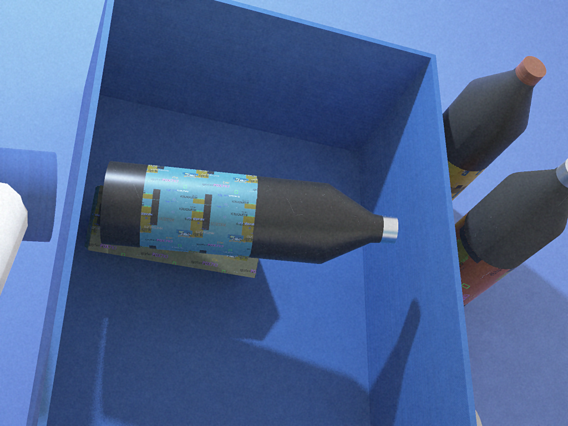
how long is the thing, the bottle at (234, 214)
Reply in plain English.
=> It comes to about 31.2 centimetres.
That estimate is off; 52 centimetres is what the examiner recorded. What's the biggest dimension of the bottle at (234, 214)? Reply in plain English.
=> 52 centimetres.
